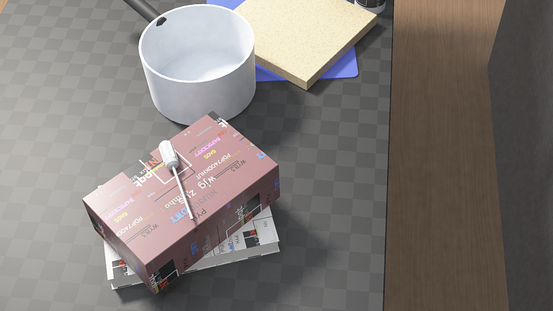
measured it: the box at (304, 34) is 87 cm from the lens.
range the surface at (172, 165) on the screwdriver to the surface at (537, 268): 65.8 cm.
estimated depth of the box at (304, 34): 87 cm.
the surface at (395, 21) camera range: 170 cm.
